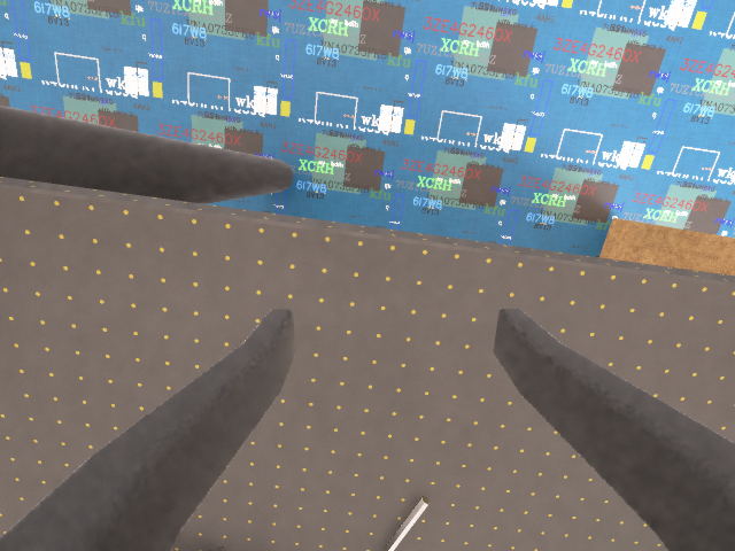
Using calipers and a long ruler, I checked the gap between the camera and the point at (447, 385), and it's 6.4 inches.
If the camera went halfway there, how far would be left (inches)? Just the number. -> 3.2
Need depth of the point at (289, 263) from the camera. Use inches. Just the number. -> 5.7
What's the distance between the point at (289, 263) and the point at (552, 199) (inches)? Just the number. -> 33.2
